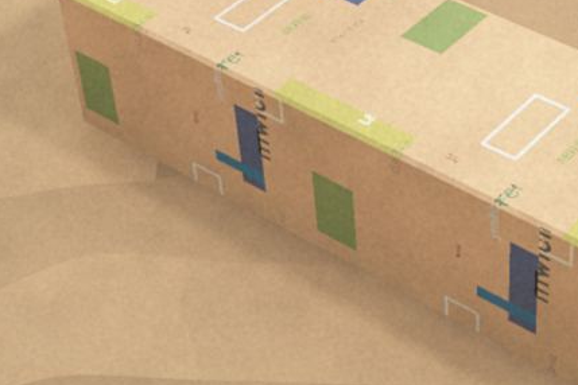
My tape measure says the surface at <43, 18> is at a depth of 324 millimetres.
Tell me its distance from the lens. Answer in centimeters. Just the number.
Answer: 32.4
